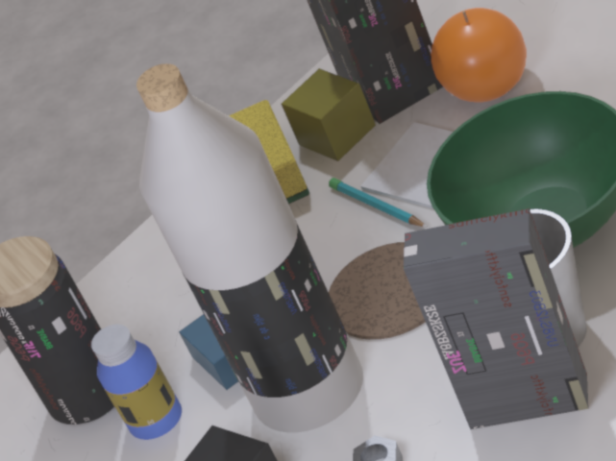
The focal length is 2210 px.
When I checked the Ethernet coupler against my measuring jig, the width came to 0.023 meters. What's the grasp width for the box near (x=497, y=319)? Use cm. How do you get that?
Depth ≈ 151.5 cm
Edge pixels: (435, 342), (560, 298)
Span in pixels = √((560 - 435)² + (342 - 298)²) = 133 px
Actual span = depth × span in pixels / focal length = 151.5 × 133 / 2210 = 9.1 cm
